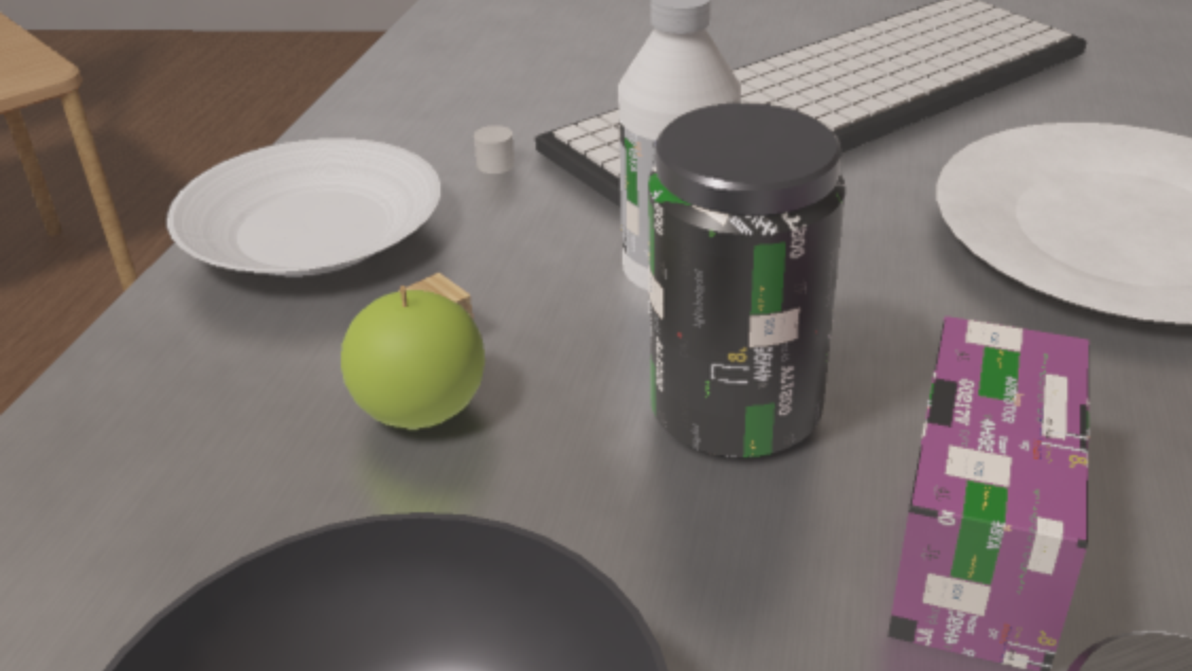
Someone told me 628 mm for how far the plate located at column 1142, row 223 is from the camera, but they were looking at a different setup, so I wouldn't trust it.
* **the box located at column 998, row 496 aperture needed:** 61 mm
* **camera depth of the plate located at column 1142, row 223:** 710 mm
